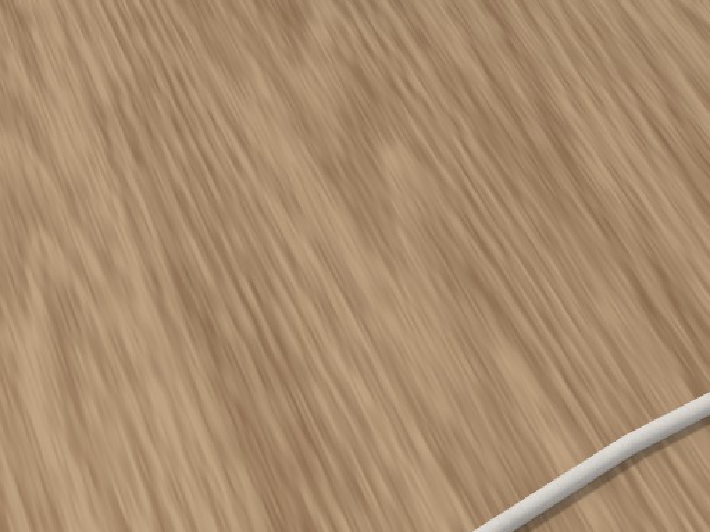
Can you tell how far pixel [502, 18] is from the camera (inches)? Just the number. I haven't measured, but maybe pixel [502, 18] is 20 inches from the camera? 25.7
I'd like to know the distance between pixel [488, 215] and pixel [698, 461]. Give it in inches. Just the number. 3.7
